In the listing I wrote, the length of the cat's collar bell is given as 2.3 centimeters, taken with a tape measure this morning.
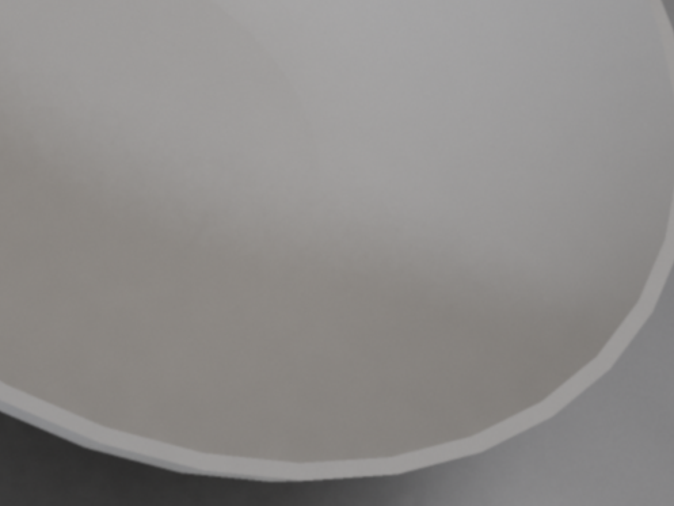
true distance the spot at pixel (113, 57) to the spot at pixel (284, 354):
6.7 centimeters
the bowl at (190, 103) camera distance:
53.1 centimeters
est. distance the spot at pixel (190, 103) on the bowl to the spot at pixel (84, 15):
2.6 centimeters
